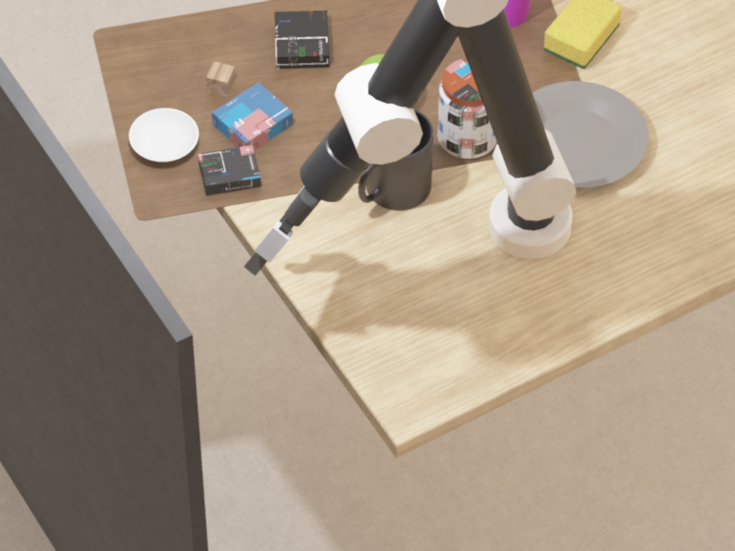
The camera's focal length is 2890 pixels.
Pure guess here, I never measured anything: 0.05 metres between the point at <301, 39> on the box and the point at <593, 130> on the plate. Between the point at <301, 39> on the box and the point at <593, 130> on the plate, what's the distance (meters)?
0.42 metres
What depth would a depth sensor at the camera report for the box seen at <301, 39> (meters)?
3.99 metres
